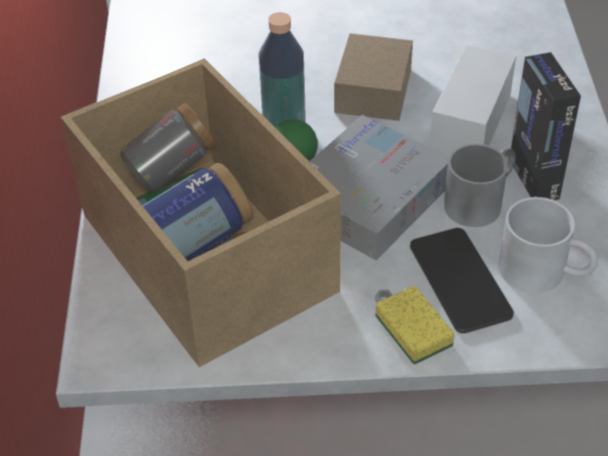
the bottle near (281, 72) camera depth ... 146 cm
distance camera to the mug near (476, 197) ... 139 cm
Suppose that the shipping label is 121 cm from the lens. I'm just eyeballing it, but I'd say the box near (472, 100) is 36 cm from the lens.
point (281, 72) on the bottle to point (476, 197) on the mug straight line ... 31 cm
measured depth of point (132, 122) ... 139 cm
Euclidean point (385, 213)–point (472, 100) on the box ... 23 cm
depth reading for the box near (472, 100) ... 149 cm
